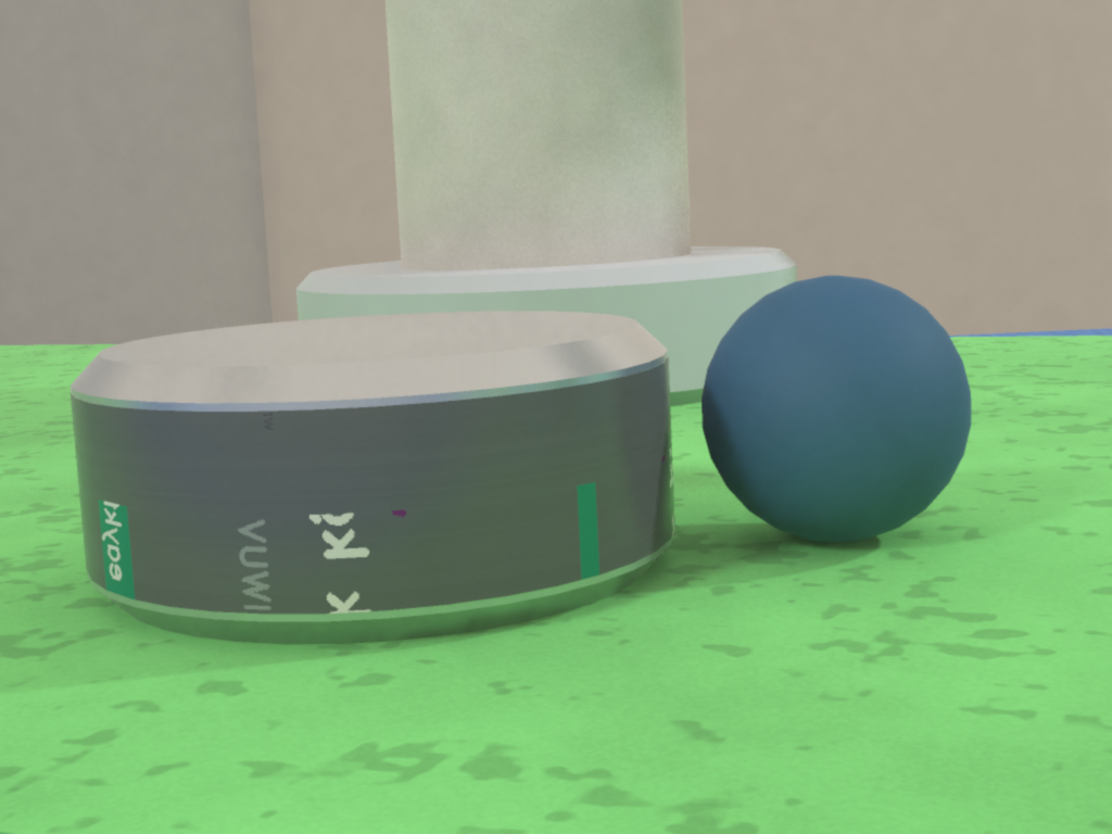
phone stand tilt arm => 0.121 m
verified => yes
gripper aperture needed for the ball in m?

Roughly 0.038 m

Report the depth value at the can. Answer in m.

Roughly 0.191 m

